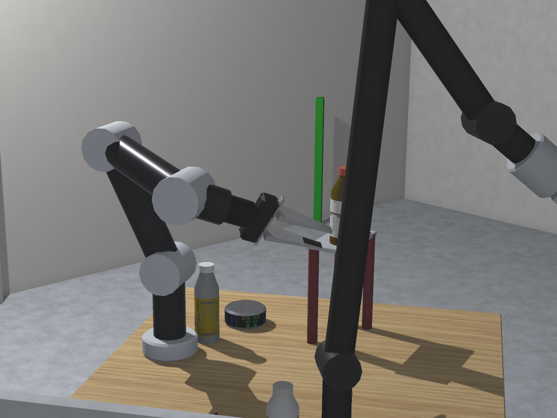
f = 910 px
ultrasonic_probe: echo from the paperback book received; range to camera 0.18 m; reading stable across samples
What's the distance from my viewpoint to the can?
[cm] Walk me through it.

Actual size ≈ 8.3 cm
Edges: (224, 314), (265, 314)
Apparent size = 265 − 224 = 41 px
Distance = focal length × actual size ÷ apparent size = 910 × 8.3 ÷ 41 = 184.2 cm
